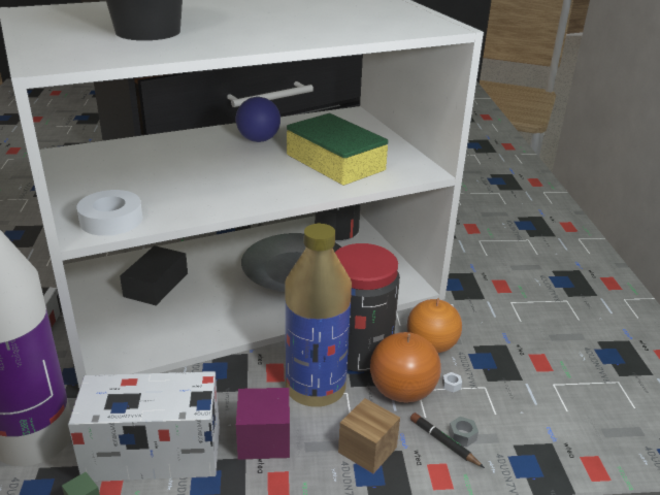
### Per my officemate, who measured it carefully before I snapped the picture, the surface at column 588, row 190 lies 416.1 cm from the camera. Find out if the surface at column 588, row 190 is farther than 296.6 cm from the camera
yep

